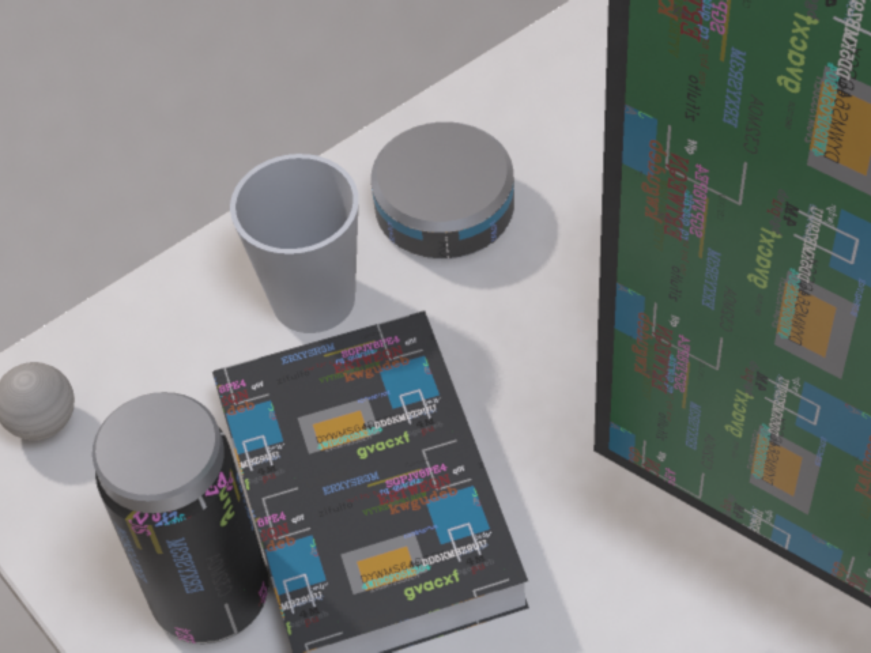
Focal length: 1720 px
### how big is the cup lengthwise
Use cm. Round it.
Roughly 10 cm.

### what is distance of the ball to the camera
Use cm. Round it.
Roughly 92 cm.

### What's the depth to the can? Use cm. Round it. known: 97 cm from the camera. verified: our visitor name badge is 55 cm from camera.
97 cm.

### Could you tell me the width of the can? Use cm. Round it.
Roughly 8 cm.

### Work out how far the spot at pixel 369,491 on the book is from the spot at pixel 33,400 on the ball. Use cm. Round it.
Roughly 18 cm.

